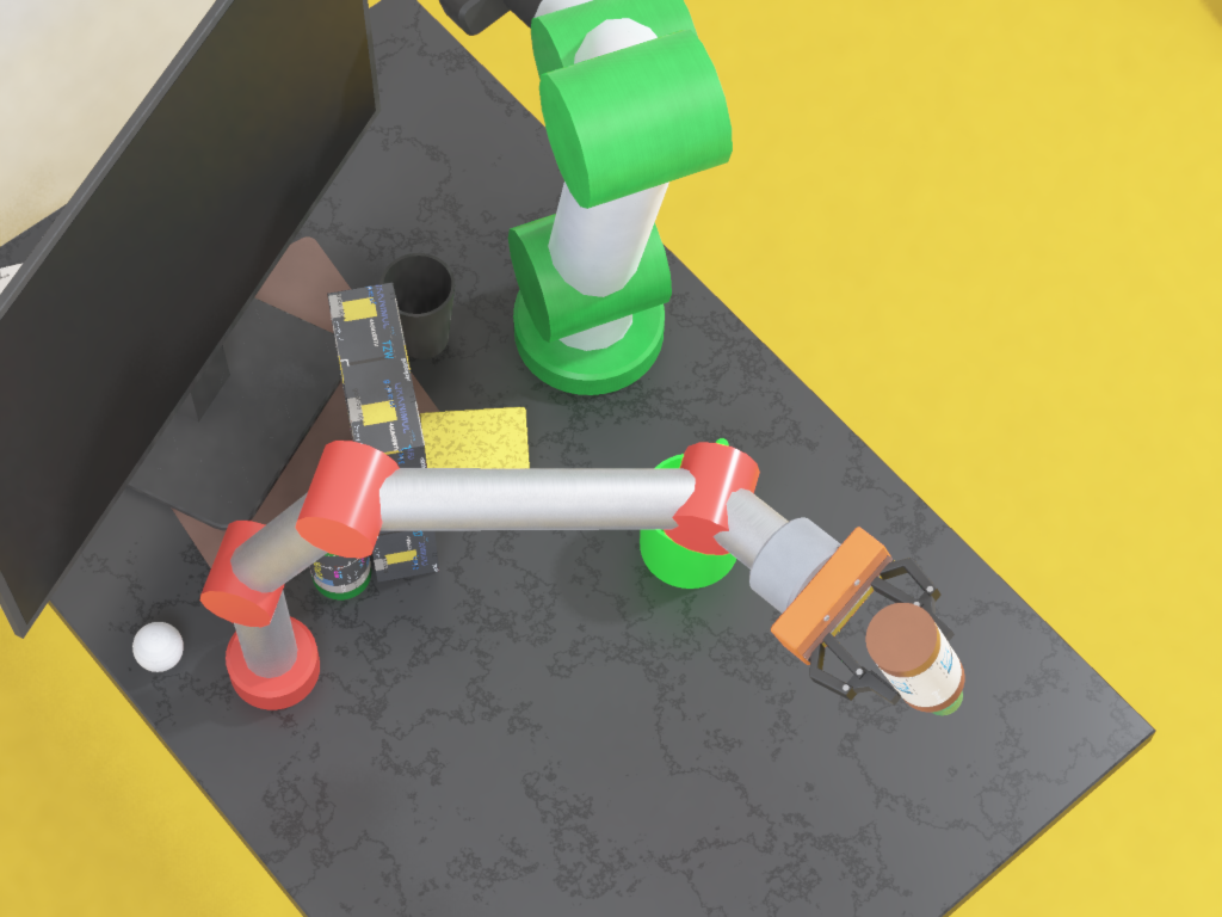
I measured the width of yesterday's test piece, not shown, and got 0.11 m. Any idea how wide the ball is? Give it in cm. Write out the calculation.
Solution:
Distance from the camera ≈ 212.4 cm
Opposite edges: (140, 629), (175, 664)
Apparent span = √((175 - 140)² + (664 - 629)²) = 49 px
Focal length ≈ 2490 px
Real span = distance from the camera × apparent span / focal length = 212.4 × 49 / 2490 = 4.2 cm
